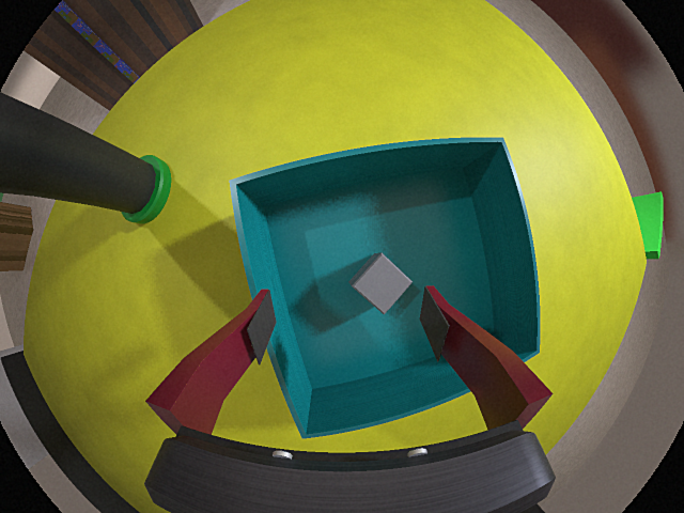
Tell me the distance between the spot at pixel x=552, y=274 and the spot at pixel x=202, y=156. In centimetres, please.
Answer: ~50.7 centimetres
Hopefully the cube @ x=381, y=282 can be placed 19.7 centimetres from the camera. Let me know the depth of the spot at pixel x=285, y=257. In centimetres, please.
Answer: ~23.5 centimetres
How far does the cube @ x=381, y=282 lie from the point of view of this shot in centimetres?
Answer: ~20 centimetres
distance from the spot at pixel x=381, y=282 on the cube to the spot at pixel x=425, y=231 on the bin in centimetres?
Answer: ~8.6 centimetres
